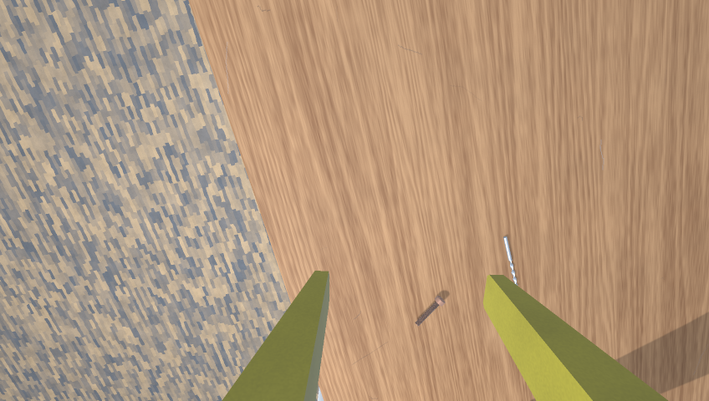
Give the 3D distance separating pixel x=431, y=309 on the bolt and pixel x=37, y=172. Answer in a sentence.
It comes to 157.5 cm.
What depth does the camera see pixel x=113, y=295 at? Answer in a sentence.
I'd estimate 136.4 cm.
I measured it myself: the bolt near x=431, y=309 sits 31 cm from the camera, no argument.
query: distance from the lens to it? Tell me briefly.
31 cm.
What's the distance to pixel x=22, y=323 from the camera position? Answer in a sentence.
It's 139.5 cm away.
